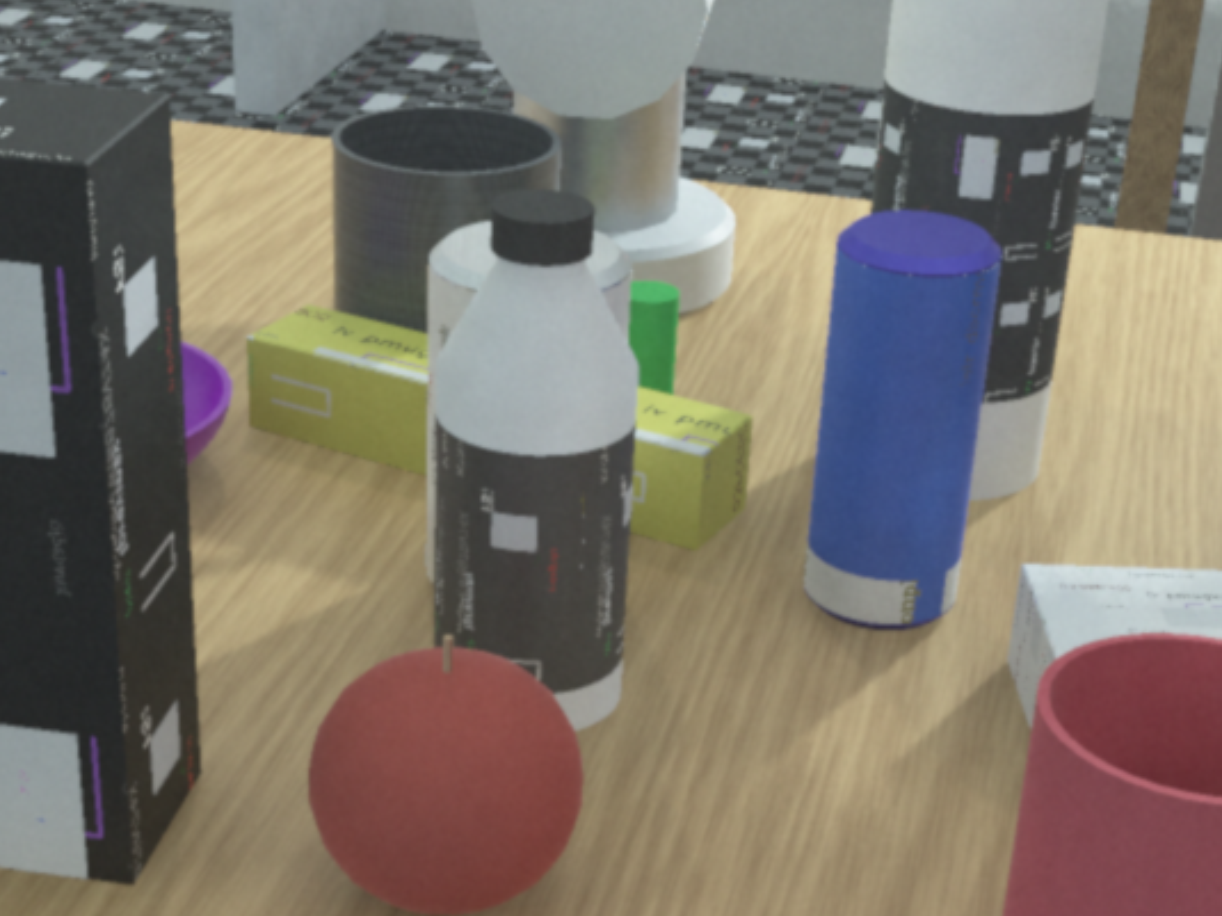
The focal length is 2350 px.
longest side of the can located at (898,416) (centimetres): 14
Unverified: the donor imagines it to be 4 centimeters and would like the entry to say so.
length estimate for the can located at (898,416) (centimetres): 14
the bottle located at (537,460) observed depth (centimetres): 69
